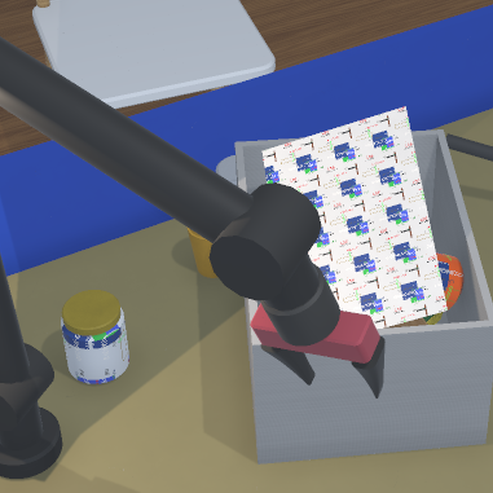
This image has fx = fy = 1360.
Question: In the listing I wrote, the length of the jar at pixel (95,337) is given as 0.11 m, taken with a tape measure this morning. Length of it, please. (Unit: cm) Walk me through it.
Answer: True span ≈ 11.0 cm (as stated)
Answer: 11.0 cm
